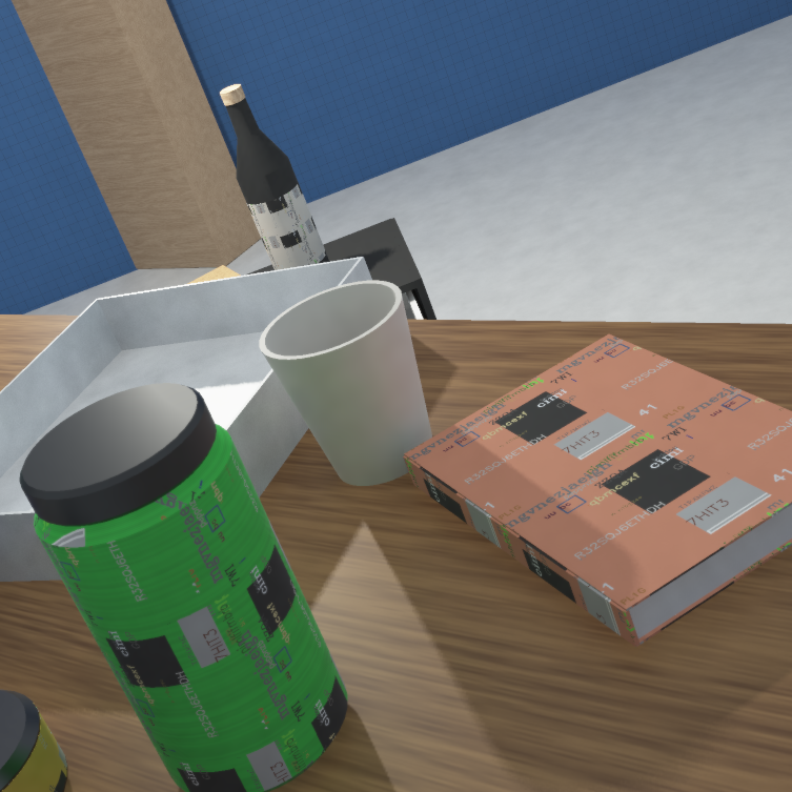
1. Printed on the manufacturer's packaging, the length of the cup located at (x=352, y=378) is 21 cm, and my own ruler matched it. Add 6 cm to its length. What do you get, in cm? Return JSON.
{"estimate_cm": 27}
